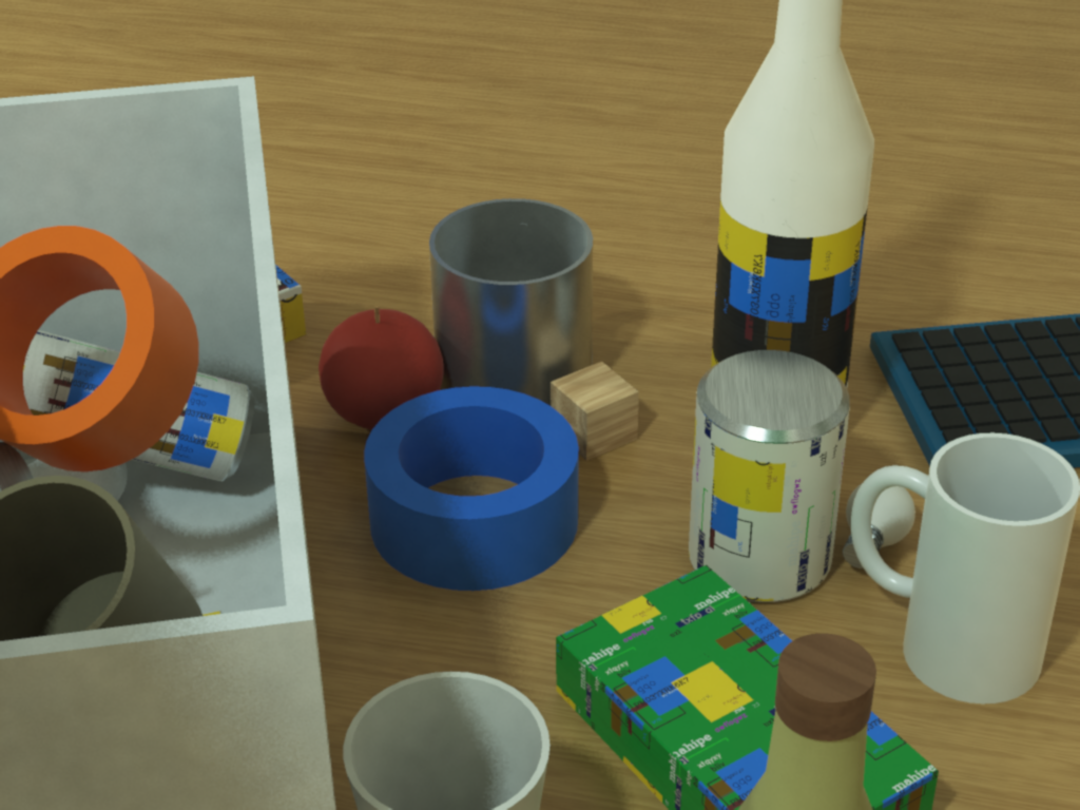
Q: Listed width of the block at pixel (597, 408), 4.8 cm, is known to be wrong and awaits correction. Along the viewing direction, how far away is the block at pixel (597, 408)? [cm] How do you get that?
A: Real size: about 4.2 cm
Edge pixels: (568, 421), (638, 391)
Size in the image = sqrt((638 - 568)^2 + (421 - 391)^2) = 76 px
Focal length: about 1830 px
Distance = focal length * real size / size in the image = 1830 * 4.2 / 76 = 101.1 cm
